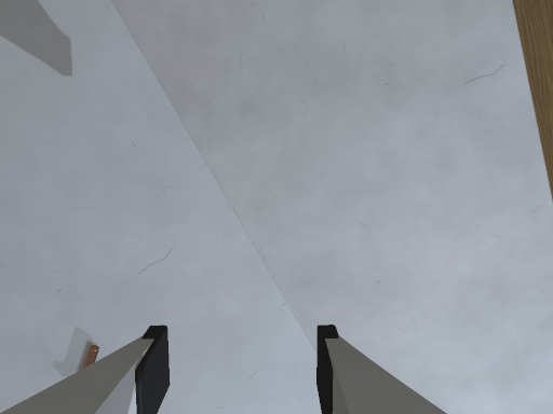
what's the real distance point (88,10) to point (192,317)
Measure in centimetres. 24.9 cm
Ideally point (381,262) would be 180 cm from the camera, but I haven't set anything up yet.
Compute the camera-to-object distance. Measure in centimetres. 35.4 cm
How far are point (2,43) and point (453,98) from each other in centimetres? 34.1 cm
